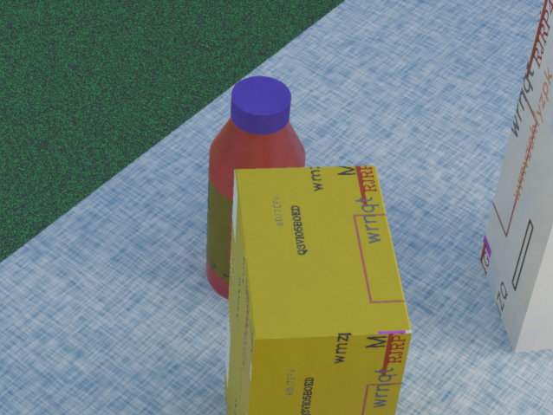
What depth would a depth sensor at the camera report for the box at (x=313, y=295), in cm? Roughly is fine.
Maybe 53 cm.
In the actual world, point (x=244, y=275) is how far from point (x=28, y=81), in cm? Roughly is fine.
Estimated: 170 cm.
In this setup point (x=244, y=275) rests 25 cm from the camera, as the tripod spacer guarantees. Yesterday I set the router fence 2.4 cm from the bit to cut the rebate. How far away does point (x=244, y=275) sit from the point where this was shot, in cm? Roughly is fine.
The camera is 25 cm from point (x=244, y=275).
